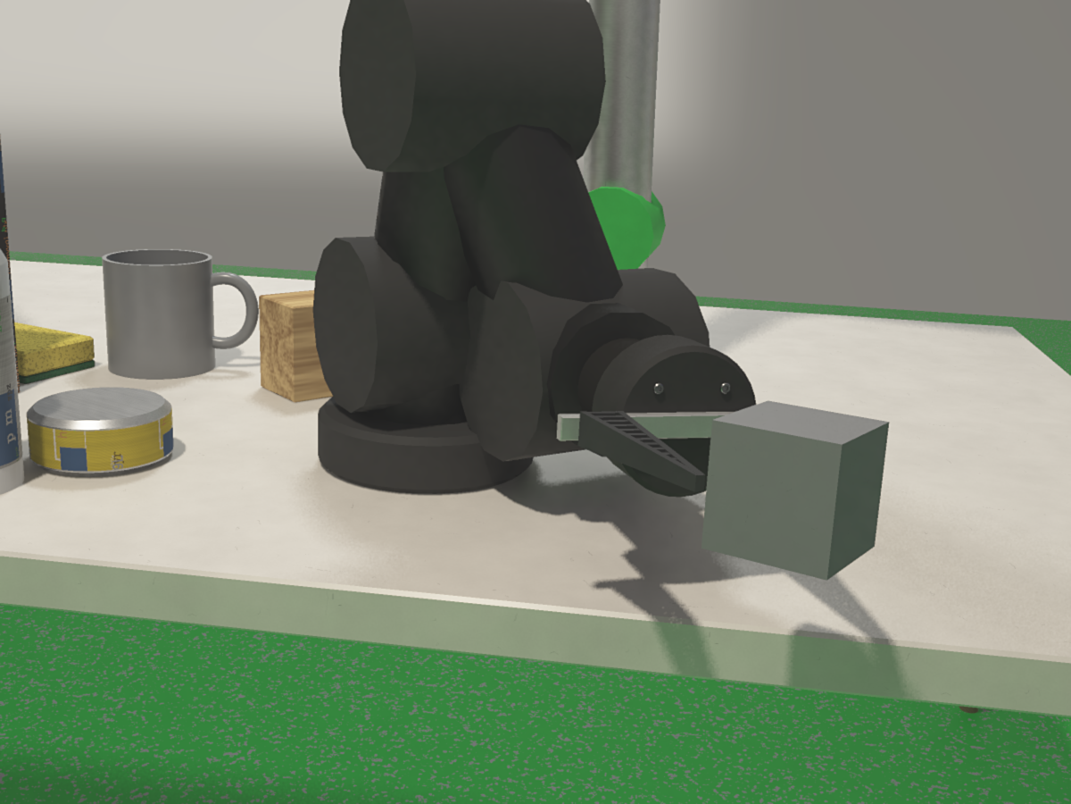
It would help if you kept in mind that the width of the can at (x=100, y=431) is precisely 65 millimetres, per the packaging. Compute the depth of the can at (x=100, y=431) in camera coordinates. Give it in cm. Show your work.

Physical size = 6.5 cm (as stated)
Edge pixels: (28, 435), (172, 428)
Apparent size = √((172 − 28)² + (435 − 428)²) = 144 px
Focal length ≈ 1200 px
Depth = focal length × physical size / apparent size = 1200 × 6.5 / 144 = 54.2 cm
